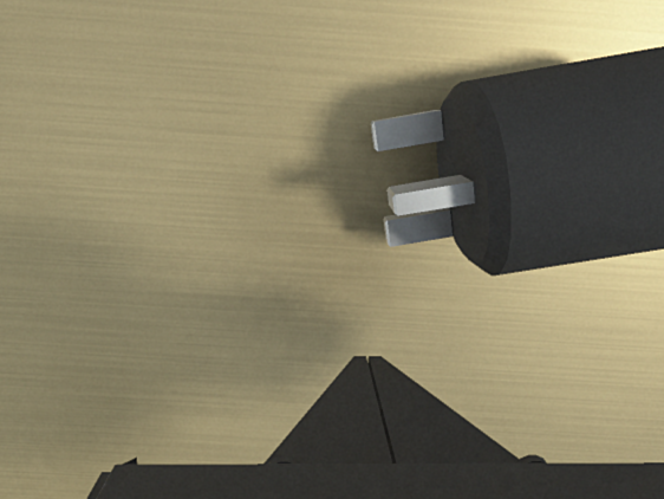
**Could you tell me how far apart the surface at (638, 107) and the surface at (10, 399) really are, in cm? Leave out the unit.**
16.5

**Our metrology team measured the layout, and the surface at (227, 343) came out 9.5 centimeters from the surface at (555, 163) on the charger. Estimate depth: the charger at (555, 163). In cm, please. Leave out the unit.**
8.2

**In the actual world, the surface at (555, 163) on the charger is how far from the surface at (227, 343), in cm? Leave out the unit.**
9.5

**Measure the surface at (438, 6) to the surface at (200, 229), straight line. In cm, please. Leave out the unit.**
7.9

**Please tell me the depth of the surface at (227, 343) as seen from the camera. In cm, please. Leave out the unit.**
13.6

